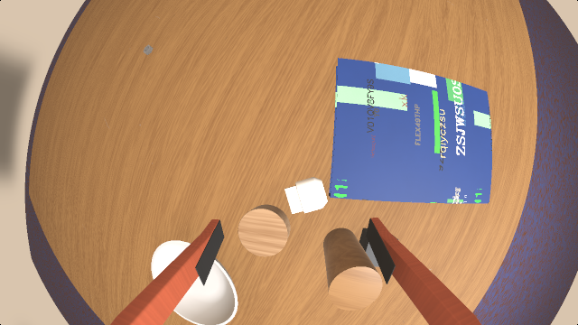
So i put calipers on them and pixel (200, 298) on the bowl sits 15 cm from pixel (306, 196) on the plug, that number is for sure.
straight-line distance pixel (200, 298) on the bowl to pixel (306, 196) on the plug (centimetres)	15
